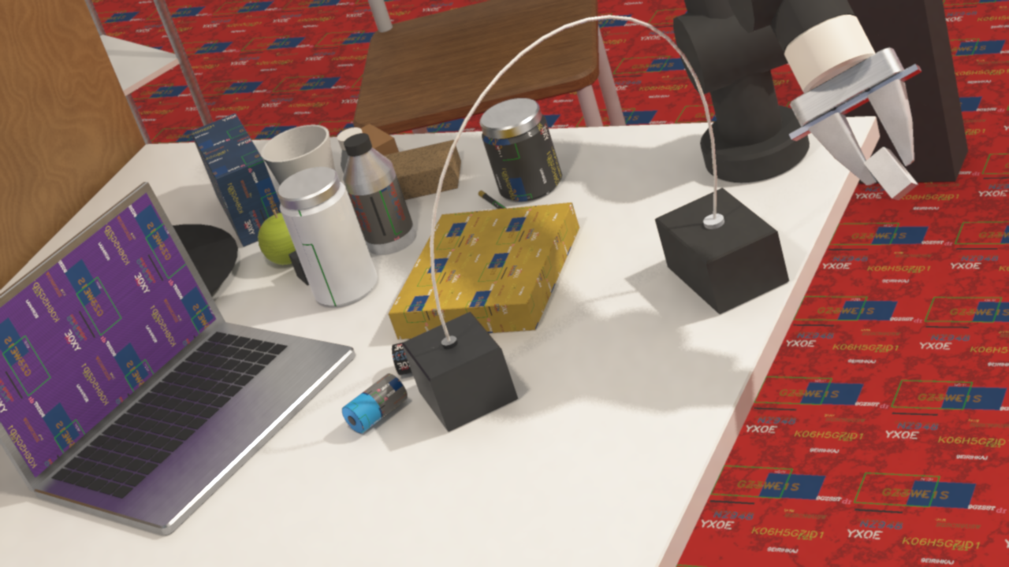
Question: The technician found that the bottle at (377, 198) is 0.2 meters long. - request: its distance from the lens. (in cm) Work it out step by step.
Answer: True size ≈ 20.0 cm (from the question)
Edge pixels: (354, 134), (396, 252)
Size in the image = √((396 − 354)² + (252 − 134)²) = 125 px
Focal length ≈ 1930 px
Depth = focal length × true size / size in the image = 1930 × 20.0 / 125 = 308.8 cm
